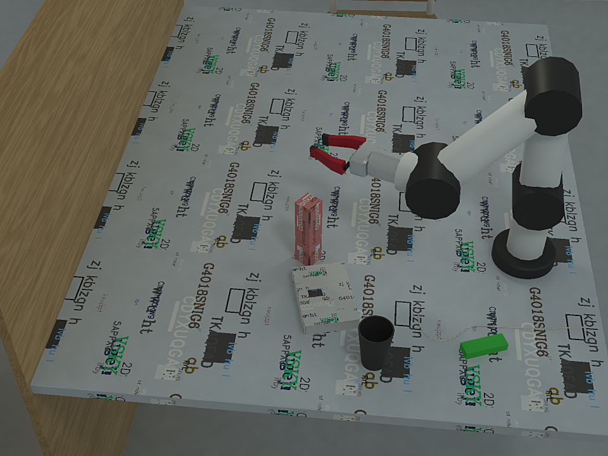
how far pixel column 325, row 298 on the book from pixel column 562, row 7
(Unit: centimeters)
About 307 centimeters.
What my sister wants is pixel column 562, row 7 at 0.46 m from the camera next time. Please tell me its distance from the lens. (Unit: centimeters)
About 444 centimeters.
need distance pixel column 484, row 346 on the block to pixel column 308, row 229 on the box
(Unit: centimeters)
About 45 centimeters.
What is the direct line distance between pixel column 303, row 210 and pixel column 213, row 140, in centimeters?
About 55 centimeters.
